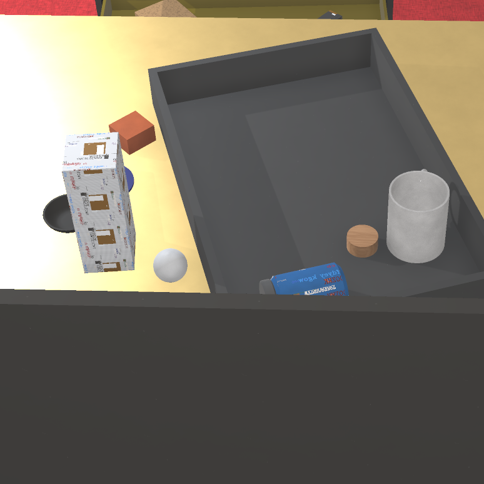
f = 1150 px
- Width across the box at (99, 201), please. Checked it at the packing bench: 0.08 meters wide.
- 0.08 meters.
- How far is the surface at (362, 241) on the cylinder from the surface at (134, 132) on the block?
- 0.42 meters.
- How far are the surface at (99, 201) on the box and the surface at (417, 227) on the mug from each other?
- 0.43 meters.
